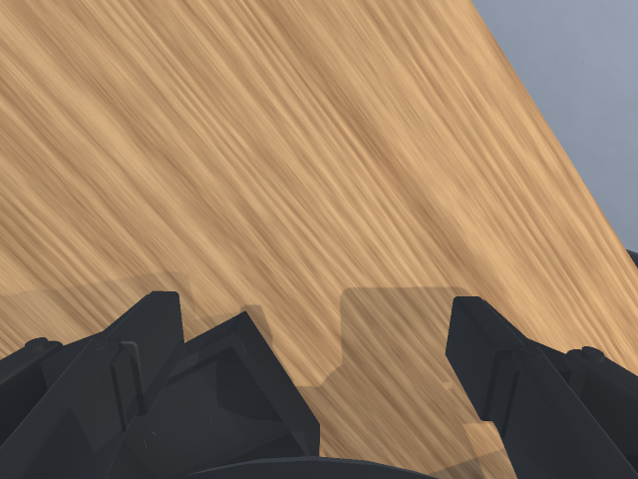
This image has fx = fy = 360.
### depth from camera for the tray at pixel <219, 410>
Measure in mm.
216

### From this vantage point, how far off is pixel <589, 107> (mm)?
542

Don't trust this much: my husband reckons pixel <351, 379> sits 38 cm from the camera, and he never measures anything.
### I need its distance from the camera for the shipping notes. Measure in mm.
213

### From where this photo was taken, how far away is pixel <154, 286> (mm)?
200

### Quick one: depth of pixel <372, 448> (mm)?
224

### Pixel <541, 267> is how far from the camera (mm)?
195

